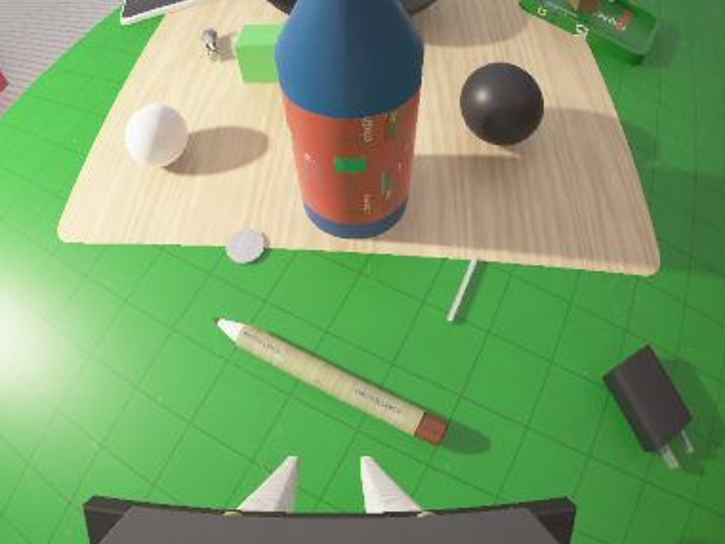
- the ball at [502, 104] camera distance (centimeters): 24.1
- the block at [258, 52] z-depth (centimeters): 28.6
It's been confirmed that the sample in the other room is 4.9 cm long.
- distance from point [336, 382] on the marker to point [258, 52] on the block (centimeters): 22
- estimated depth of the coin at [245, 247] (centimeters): 24.6
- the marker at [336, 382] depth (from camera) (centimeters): 20.2
